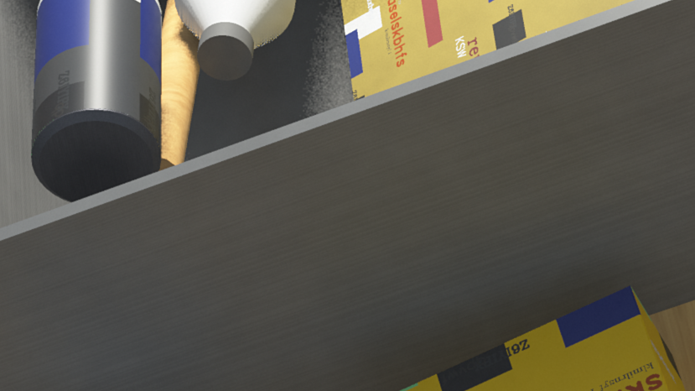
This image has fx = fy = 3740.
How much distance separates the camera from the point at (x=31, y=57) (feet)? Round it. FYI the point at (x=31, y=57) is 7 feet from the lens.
7
